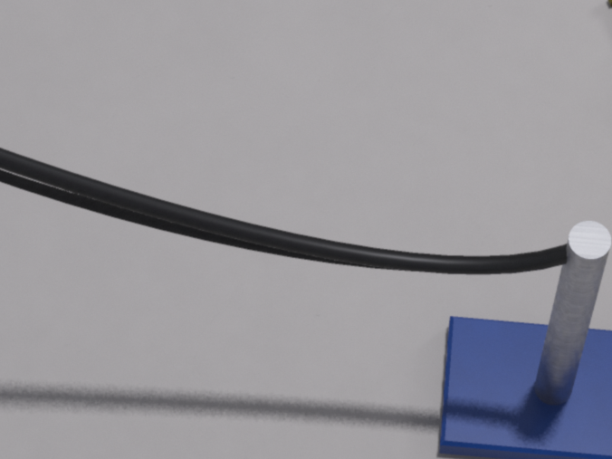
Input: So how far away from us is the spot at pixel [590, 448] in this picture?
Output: 1.31 m.
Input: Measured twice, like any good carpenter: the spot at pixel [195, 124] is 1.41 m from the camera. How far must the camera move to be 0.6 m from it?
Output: Going by the figure you gave, it's 0.81 m.
